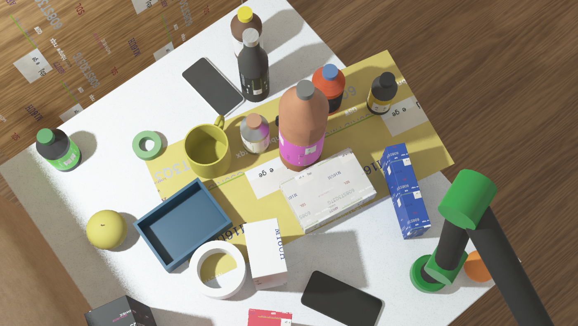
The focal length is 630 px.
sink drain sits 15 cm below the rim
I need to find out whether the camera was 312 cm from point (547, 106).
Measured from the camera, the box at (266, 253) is 108 cm away.
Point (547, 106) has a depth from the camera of 234 cm.
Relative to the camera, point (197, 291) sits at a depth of 123 cm.
